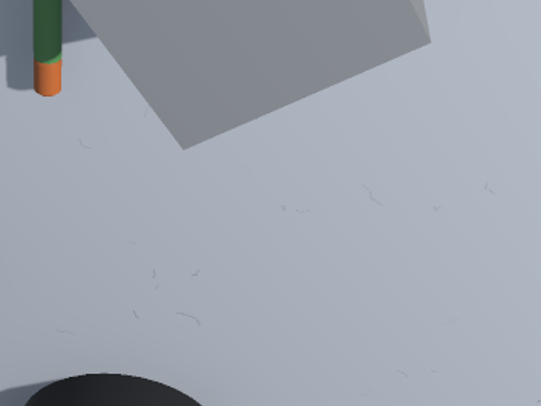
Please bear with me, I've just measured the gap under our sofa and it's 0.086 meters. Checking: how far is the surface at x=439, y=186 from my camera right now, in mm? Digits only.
307

